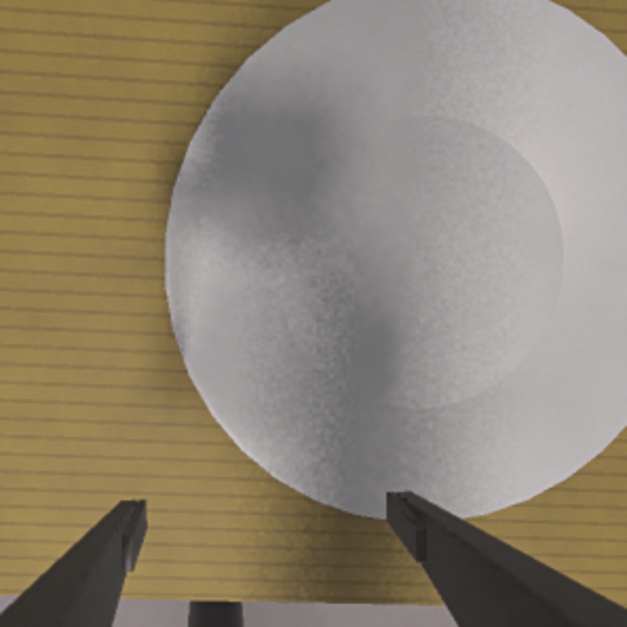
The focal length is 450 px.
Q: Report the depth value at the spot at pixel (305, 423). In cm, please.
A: 20 cm
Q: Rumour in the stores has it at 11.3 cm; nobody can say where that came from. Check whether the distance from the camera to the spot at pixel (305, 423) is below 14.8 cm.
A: no
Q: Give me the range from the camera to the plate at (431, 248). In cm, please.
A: 21.6 cm
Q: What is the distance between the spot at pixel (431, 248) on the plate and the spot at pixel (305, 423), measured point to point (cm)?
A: 9.7 cm
